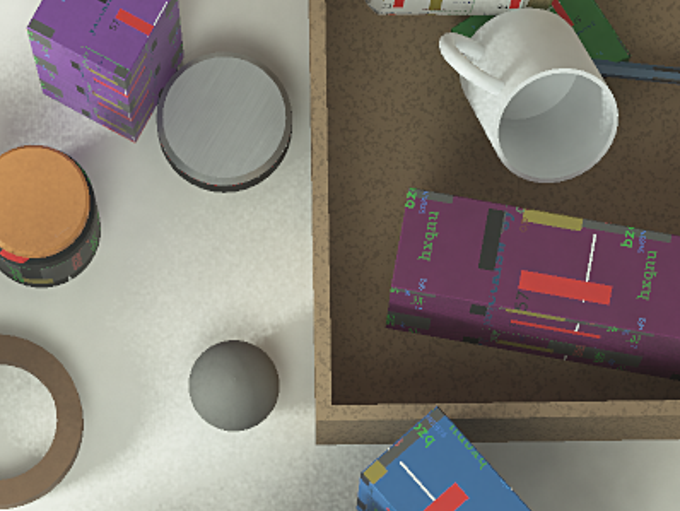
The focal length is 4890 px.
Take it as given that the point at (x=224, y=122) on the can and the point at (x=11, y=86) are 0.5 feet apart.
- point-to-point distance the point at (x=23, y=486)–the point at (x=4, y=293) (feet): 0.4
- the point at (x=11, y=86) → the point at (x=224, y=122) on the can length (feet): 0.5
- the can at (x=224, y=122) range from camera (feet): 10.7
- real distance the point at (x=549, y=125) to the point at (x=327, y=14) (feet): 0.6
